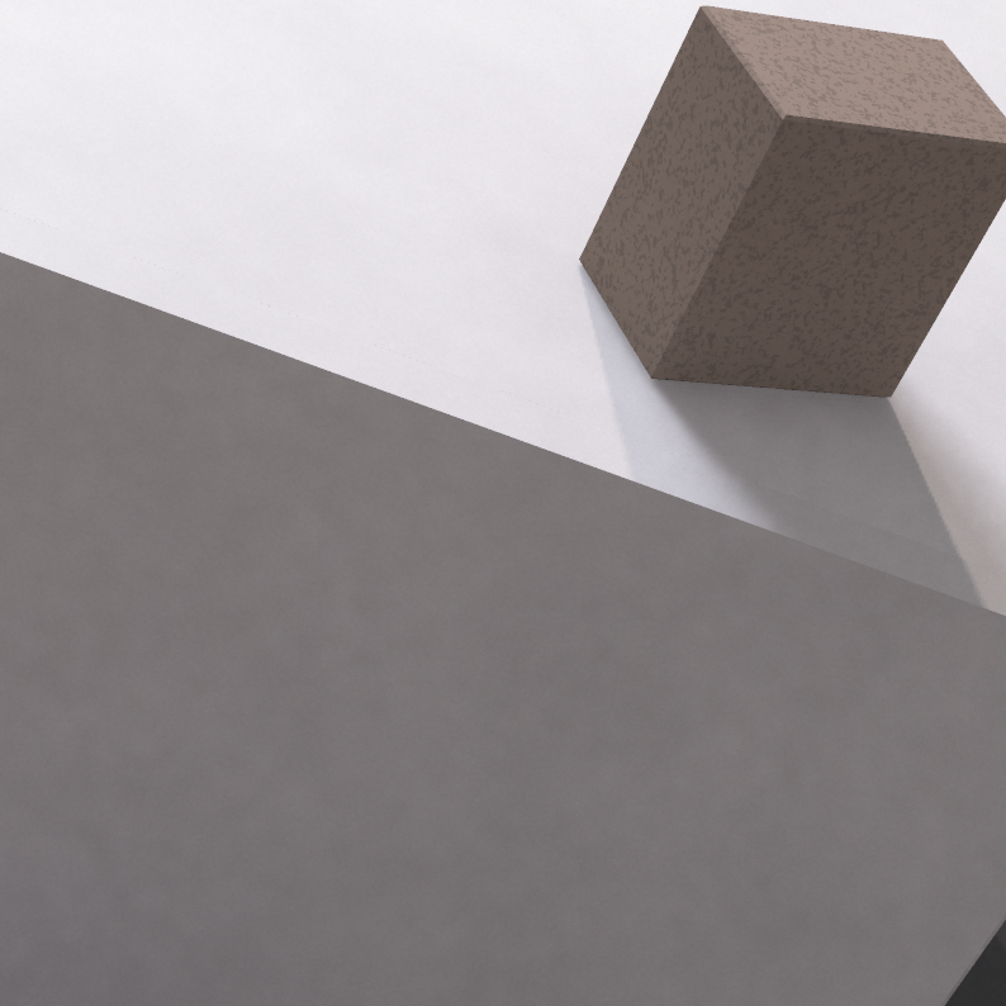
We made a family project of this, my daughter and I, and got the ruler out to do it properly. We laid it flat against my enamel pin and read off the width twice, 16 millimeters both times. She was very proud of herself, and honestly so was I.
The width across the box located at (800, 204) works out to 73 millimeters.
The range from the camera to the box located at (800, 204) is 569 millimeters.
